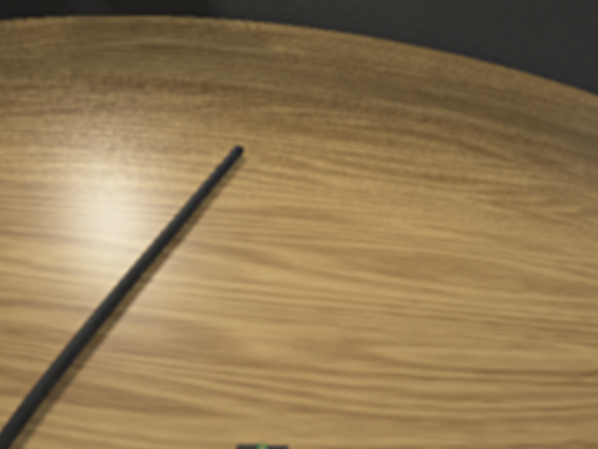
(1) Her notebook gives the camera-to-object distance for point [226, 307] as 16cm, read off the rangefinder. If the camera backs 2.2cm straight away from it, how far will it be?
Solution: That comes to 18.2cm.
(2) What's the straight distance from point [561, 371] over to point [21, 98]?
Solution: As the crow flies, point [561, 371] to point [21, 98] is 29.4cm.
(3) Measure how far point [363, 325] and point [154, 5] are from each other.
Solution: Taking depth into account, point [363, 325] and point [154, 5] are 50.8cm apart.
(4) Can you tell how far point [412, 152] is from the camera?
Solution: The z-distance from the camera to point [412, 152] is 24.6cm.
